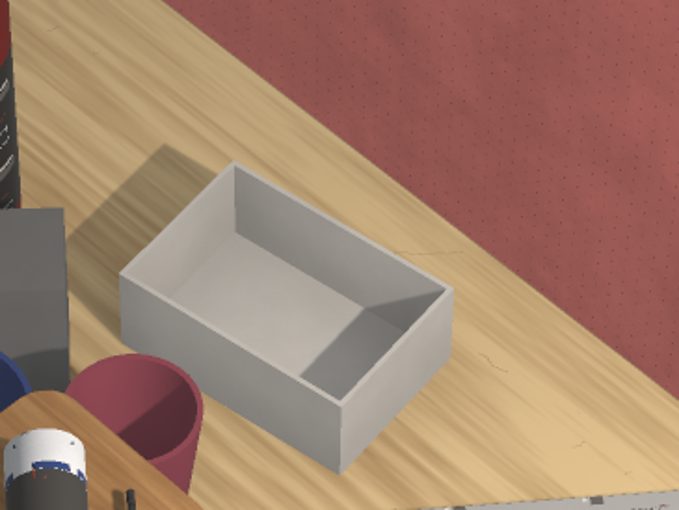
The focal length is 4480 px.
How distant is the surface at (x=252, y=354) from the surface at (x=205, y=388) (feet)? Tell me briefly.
Somewhere around 0.2 ft.
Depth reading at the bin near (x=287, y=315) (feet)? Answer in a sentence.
It's 7.3 ft away.
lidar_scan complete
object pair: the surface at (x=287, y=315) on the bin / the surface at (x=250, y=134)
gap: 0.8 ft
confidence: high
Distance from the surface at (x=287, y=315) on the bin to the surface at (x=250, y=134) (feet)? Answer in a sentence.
It comes to 0.8 ft.
